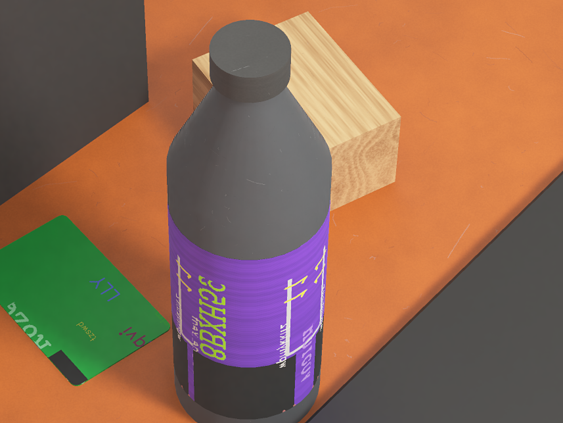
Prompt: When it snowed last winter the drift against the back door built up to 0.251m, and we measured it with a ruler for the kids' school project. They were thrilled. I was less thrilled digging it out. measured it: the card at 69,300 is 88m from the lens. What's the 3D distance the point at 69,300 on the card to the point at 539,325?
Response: 0.212m.

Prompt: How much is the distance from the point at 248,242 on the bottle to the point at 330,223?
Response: 0.185m.

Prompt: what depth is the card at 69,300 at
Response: Roughly 0.911m. The 88m figure must have the wrong number or unit.

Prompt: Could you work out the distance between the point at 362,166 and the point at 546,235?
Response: 0.091m.

